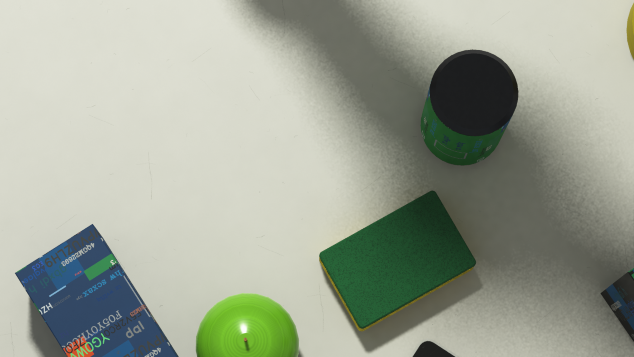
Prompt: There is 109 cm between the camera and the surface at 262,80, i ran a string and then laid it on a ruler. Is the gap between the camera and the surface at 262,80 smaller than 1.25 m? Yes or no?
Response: yes

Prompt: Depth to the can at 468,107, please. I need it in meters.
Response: 0.99 m

